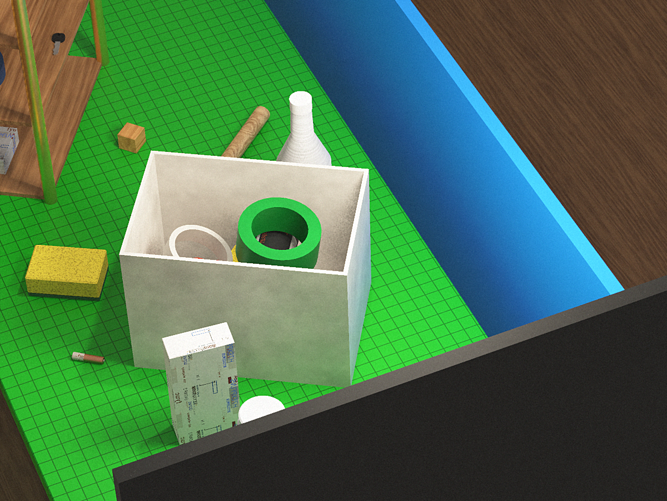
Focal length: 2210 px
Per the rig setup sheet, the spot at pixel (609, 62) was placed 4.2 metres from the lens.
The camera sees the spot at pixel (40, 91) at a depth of 2.9 metres.
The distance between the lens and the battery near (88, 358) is 2.74 metres.
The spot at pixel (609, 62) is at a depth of 4.2 metres.
